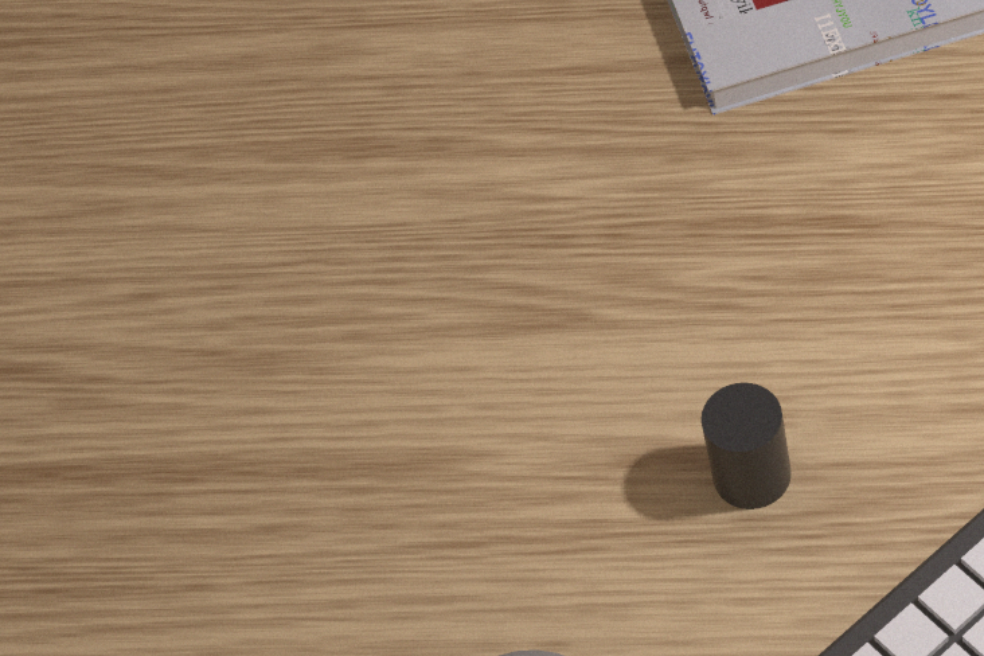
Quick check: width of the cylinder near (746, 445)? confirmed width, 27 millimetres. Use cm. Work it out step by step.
Physical span ≈ 2.7 cm, as given
There's nothing to calculate: the width is 2.7 cm.
